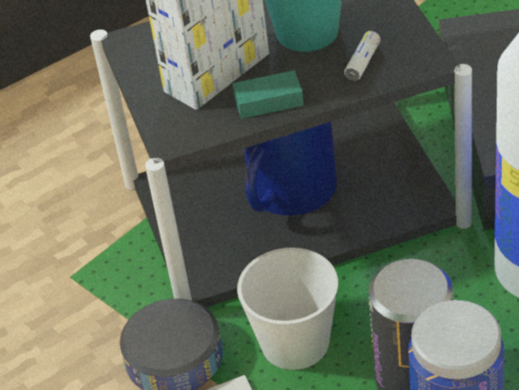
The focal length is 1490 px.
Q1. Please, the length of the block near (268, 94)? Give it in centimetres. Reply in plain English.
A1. close to 5.4 centimeters

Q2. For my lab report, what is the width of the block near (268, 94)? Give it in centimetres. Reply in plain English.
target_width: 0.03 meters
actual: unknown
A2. Around 3.1 centimeters across.

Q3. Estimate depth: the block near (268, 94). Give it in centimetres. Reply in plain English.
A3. That's 122.2 centimeters.

